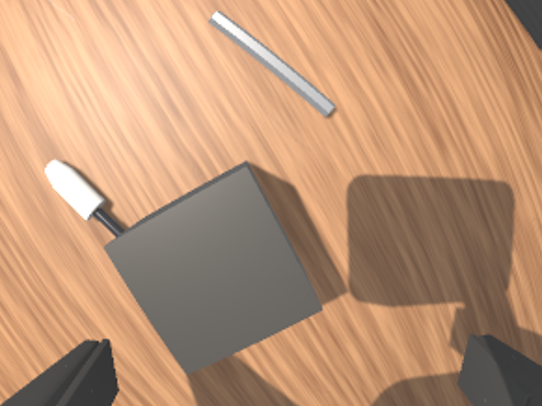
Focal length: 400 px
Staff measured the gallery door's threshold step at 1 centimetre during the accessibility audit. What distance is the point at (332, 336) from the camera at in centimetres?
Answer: 15.1
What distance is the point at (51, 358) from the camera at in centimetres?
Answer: 14.5
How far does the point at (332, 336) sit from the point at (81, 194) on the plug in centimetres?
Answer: 10.9
